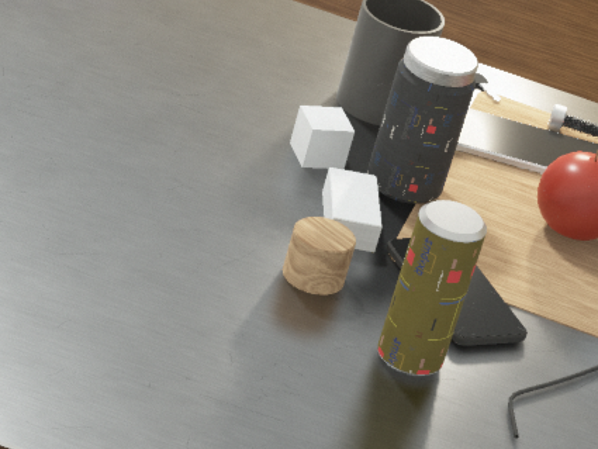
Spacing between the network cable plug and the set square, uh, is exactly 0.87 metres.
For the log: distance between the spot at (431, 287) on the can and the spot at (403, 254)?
My estimate is 0.18 metres.
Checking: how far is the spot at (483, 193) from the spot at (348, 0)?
2.13 metres or so.
